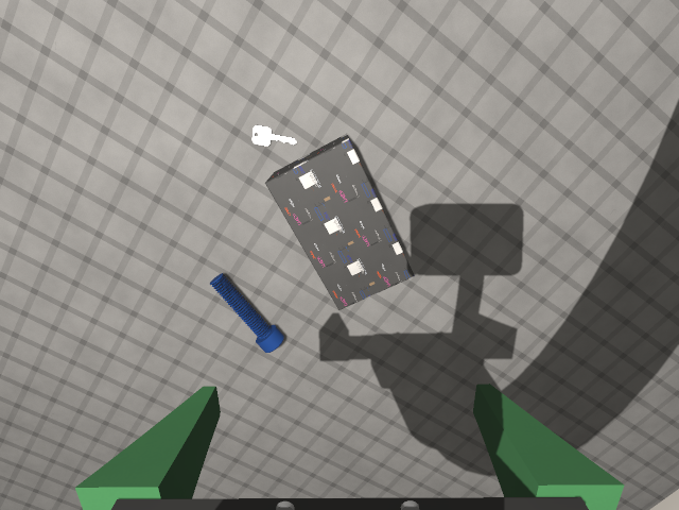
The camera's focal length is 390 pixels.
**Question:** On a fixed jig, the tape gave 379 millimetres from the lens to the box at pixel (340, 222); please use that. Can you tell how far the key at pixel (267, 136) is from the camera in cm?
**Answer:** Depth: 40.5 centimetres.

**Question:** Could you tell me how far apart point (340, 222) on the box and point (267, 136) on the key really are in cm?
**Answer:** I get 12.2 centimetres.

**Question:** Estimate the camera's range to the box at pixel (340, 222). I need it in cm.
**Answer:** I'll go with the given 37.9 centimetres.

